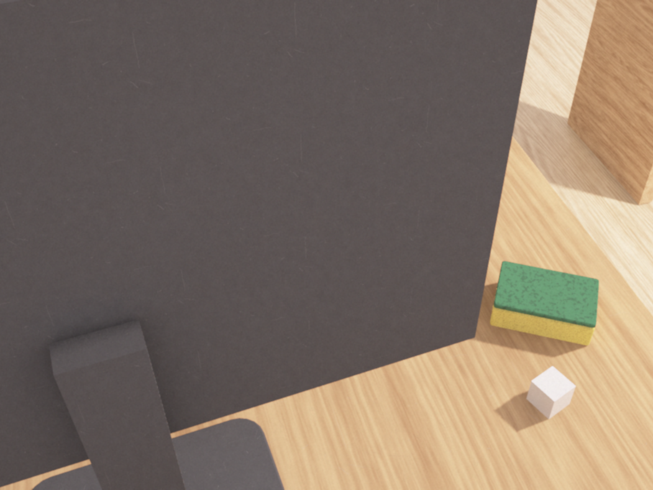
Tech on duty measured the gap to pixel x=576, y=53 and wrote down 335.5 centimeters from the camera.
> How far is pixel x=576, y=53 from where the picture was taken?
335.5 centimeters
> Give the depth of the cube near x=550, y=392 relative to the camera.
around 96.3 centimeters
